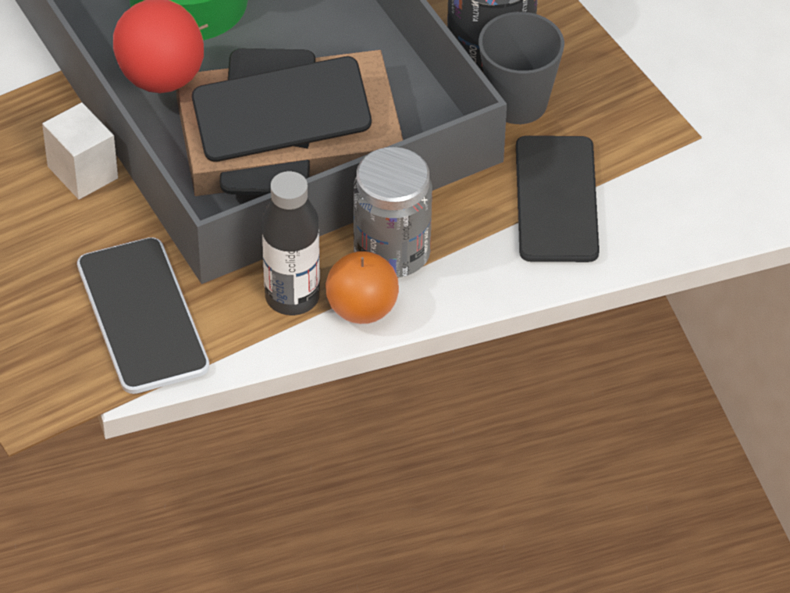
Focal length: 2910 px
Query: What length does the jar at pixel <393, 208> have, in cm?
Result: Around 10 cm.
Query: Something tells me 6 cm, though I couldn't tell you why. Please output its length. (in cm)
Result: Around 10 cm.
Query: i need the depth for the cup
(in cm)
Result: Around 264 cm.
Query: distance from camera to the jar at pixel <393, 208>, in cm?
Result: Around 244 cm.
